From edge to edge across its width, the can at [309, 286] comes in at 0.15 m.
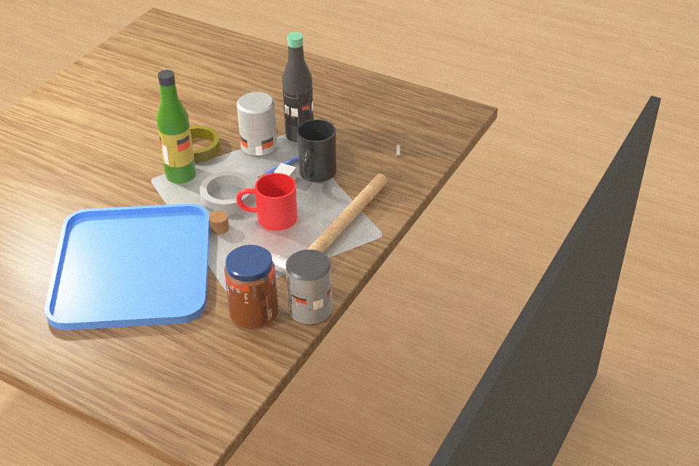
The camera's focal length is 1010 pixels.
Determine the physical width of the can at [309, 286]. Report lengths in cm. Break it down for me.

True span = 15.0 cm (given)
So the width is 15.0 cm.
